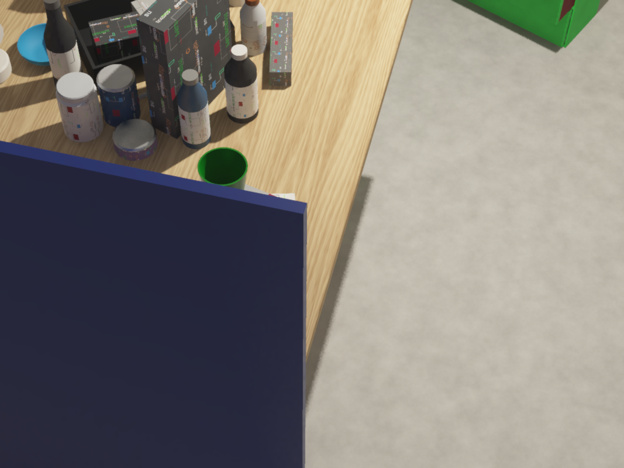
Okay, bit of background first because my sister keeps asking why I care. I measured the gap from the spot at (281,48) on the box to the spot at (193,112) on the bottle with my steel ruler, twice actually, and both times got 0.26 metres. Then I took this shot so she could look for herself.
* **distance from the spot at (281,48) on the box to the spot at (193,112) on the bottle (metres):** 0.26
